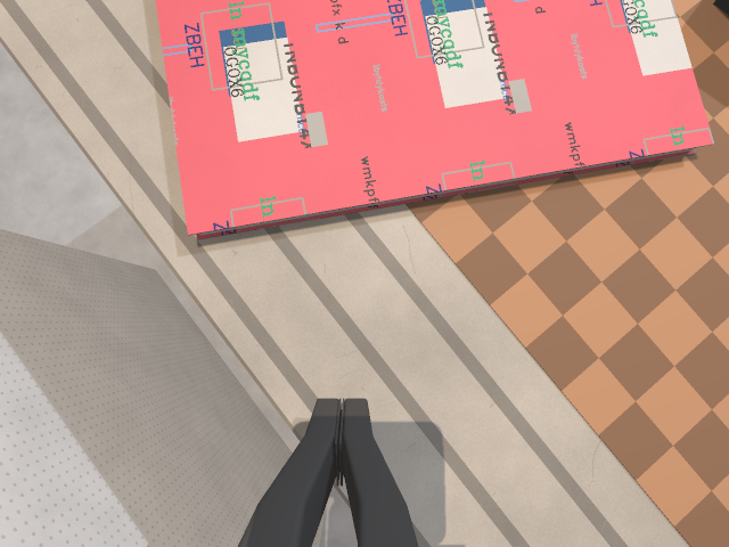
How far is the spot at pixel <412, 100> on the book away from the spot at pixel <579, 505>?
~17.7 centimeters
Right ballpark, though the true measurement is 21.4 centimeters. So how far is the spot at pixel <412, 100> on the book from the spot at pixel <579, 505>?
21.4 centimeters
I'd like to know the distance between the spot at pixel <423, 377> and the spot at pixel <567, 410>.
~7.3 centimeters
